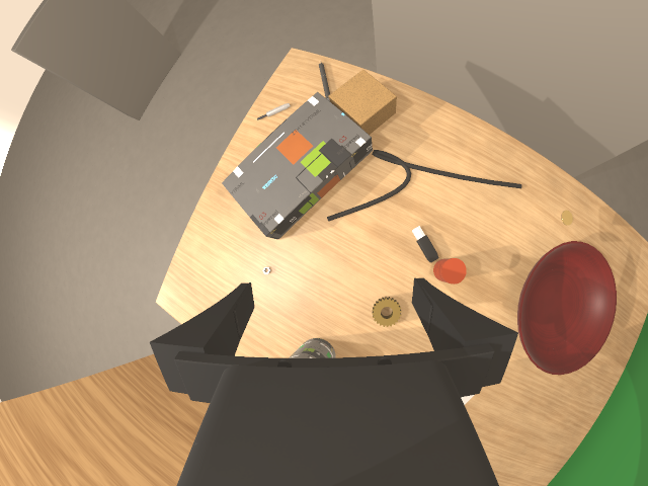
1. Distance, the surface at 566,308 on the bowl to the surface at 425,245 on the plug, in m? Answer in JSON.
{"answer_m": 0.252}
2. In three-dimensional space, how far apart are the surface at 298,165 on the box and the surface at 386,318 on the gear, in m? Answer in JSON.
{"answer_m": 0.229}
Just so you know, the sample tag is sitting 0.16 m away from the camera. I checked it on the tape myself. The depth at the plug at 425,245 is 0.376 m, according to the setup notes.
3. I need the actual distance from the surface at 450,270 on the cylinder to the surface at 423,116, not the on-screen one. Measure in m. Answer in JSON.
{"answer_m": 0.235}
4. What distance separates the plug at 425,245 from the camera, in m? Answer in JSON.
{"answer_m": 0.376}
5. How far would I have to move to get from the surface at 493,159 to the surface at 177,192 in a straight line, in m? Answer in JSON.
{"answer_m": 1.456}
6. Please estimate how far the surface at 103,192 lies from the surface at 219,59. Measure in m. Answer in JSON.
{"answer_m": 1.123}
